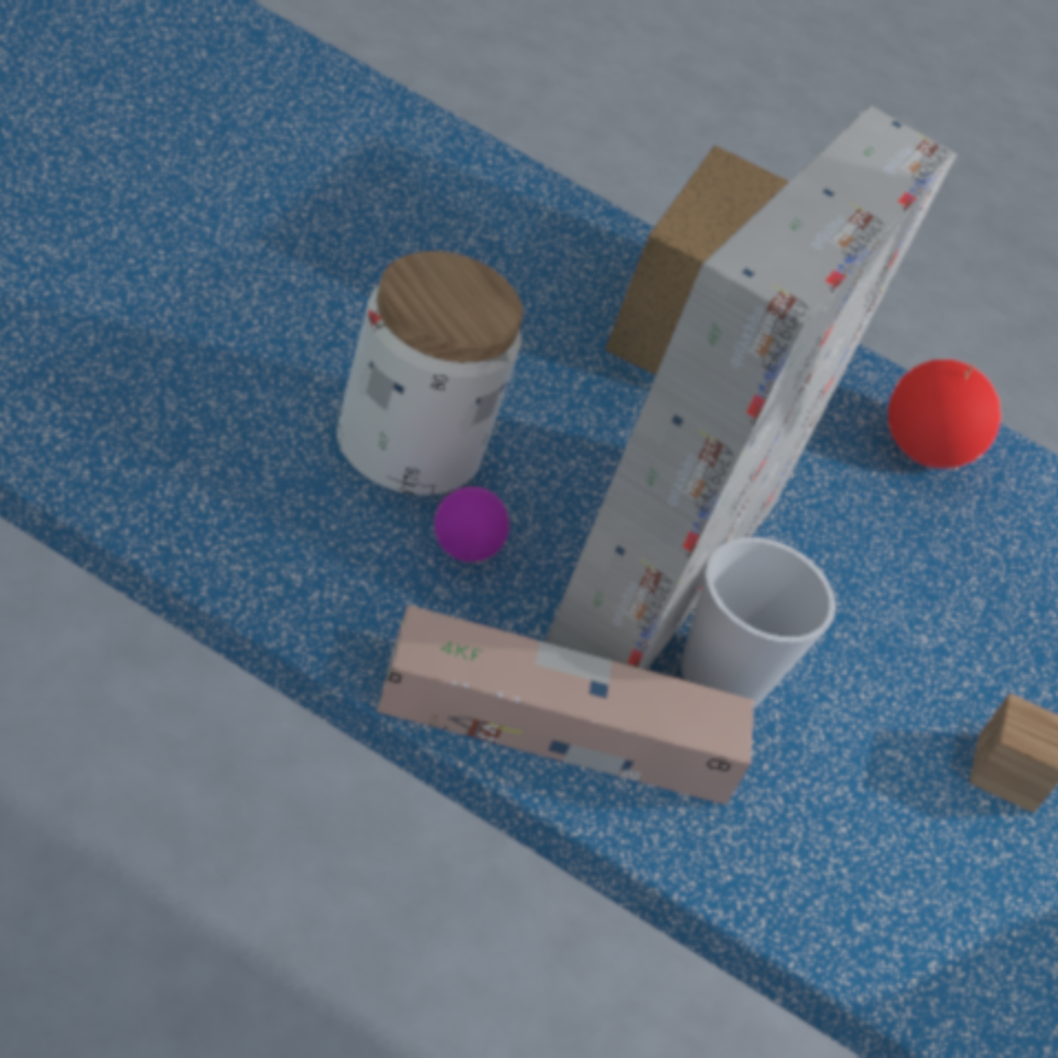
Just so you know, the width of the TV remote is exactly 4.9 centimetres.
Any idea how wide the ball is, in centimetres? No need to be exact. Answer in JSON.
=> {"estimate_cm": 4}
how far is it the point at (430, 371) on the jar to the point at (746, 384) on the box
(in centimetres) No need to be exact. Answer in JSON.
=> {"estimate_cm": 22}
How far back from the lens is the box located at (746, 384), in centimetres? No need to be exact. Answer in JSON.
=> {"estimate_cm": 79}
